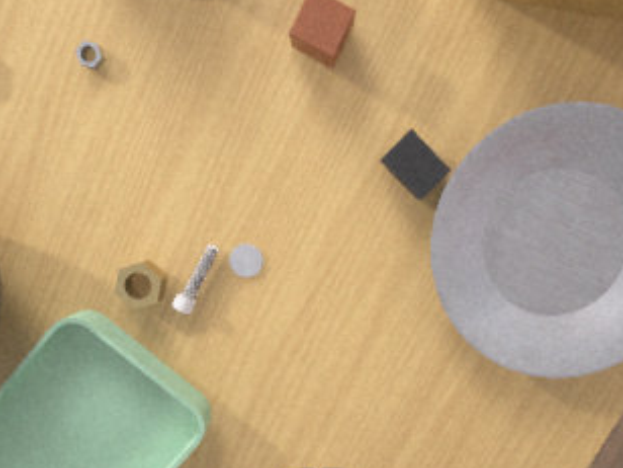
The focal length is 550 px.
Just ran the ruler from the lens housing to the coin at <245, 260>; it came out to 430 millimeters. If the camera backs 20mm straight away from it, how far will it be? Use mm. 450mm
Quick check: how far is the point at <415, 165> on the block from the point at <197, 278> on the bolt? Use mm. 182mm
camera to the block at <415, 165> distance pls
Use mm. 397mm
